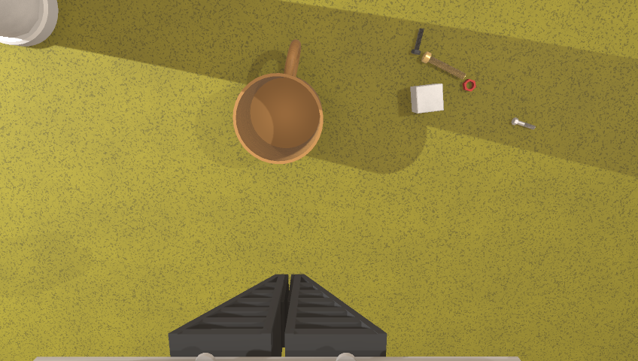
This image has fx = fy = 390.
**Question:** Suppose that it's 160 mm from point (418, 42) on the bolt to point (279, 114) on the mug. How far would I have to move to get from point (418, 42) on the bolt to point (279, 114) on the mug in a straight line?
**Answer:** 160 mm.

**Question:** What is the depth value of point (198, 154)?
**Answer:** 431 mm.

